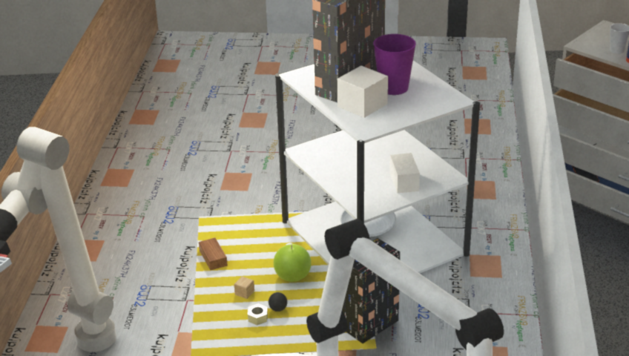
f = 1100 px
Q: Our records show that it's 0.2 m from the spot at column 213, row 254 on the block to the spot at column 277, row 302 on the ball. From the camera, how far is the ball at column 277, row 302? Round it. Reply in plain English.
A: 2 m from the camera.
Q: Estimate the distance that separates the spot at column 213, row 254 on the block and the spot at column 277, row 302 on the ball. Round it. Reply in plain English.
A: I get 0.2 m.
